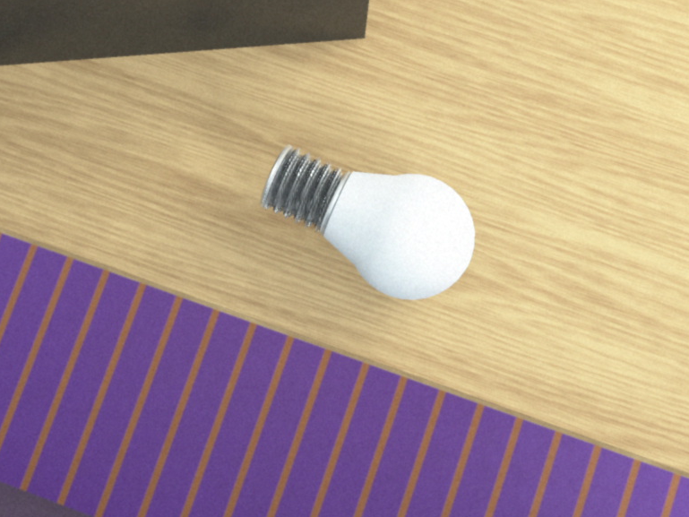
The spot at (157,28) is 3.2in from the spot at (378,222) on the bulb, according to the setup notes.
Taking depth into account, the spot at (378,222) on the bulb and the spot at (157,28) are 3.2in apart.
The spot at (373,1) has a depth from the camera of 9.2in.
